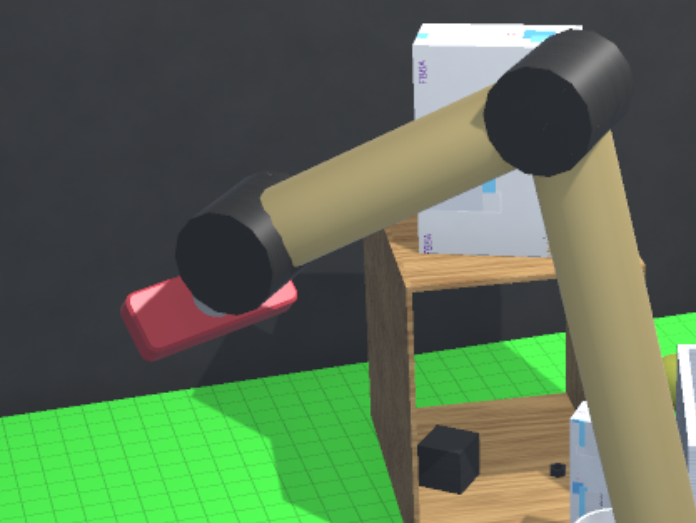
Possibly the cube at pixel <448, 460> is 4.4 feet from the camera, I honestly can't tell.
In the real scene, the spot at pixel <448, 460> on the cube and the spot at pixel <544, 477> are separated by 0.4 feet, point to point.
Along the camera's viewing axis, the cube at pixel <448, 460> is 7.5 feet out.
